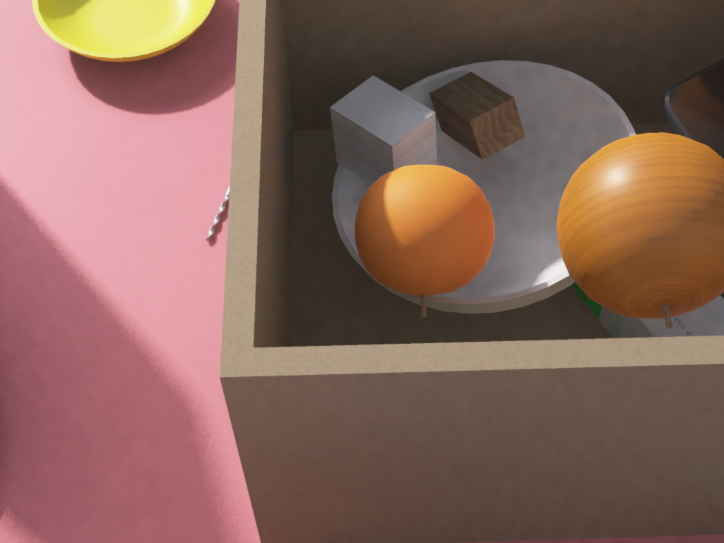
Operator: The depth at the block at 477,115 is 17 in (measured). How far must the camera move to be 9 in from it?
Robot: 8 in
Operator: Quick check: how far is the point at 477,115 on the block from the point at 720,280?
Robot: 5 in
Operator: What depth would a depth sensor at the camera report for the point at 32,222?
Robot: 19 in
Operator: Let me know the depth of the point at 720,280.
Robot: 14 in
